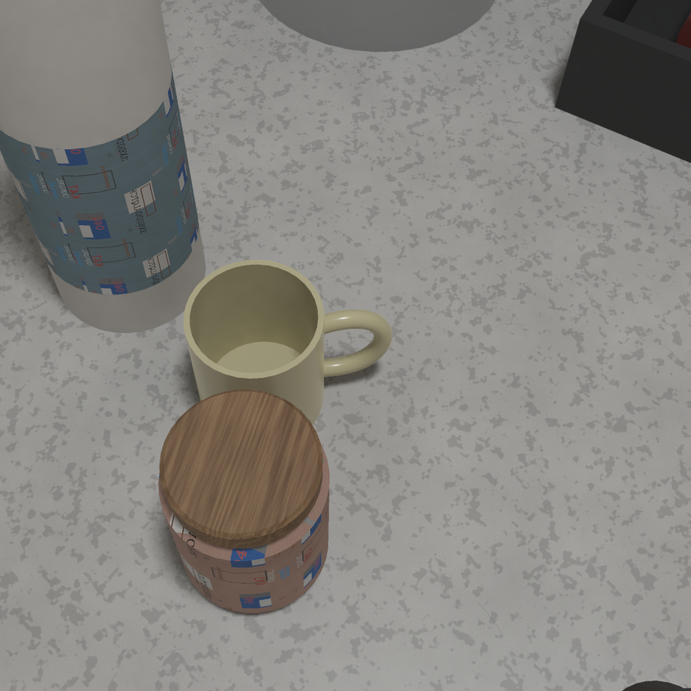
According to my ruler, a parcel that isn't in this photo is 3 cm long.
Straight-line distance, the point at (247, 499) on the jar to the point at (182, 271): 18 cm.
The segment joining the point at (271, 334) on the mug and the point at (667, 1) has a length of 41 cm.
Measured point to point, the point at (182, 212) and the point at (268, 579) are 20 cm apart.
